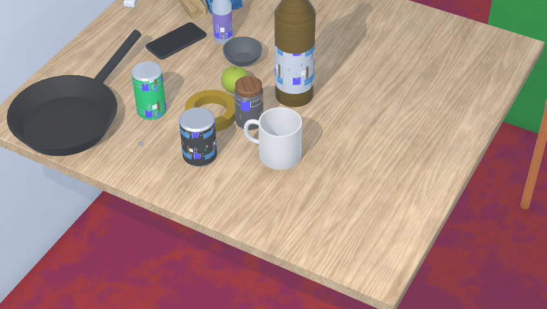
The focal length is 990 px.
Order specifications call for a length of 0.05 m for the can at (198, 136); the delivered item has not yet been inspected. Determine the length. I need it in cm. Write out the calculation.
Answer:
Depth: about 207.1 cm
Edge pixels: (195, 107), (200, 166)
Size in pixels = sqrt((200 - 195)^2 + (166 - 107)^2) = 59 px
Physical size = depth * size in pixels / focal length = 207.1 * 59 / 990 = 12.3 cm
